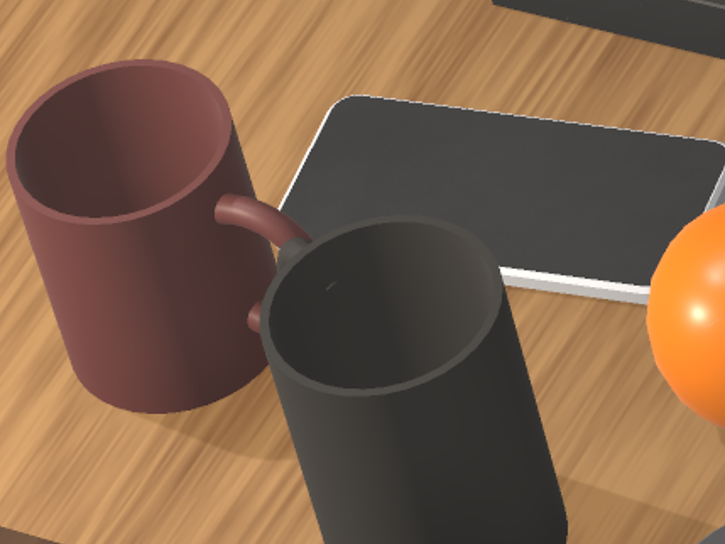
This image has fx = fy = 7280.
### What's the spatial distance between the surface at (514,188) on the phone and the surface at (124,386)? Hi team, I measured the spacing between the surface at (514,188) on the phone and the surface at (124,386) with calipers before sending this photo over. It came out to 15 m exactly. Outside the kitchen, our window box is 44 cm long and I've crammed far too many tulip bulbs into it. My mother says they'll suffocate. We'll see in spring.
It looks closer to 15 cm, so I'd double-check that 15 m.

